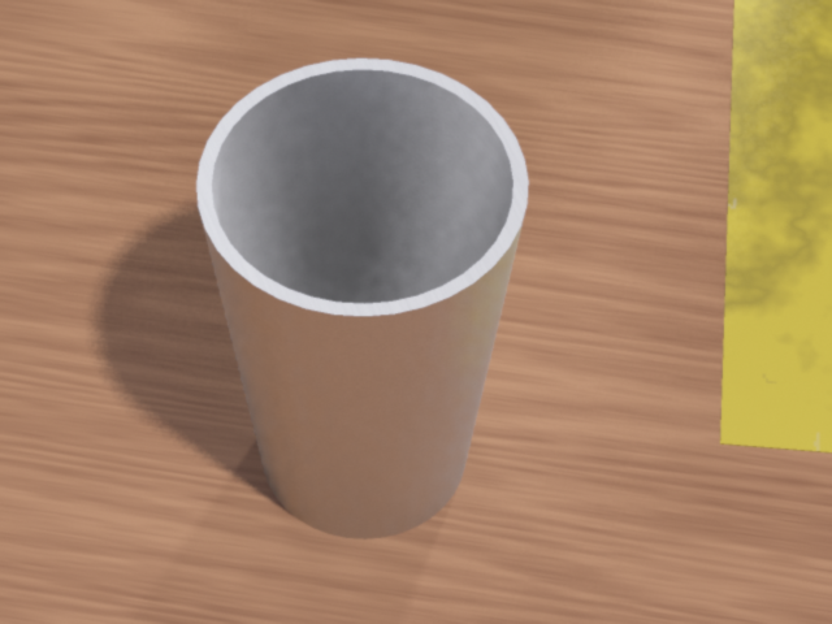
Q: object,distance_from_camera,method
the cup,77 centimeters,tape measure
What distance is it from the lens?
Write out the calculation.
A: Distance from the camera ≈ 77.0 cm (from the question)
There's nothing to calculate: the depth is 77.0 cm.
